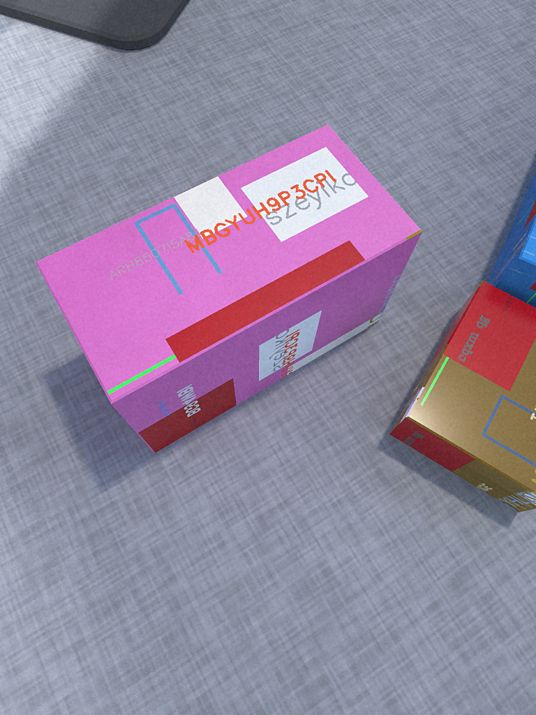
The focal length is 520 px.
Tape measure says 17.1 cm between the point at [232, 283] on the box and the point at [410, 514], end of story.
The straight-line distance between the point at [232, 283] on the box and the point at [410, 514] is 17.1 cm.
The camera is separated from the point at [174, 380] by 23.5 cm.
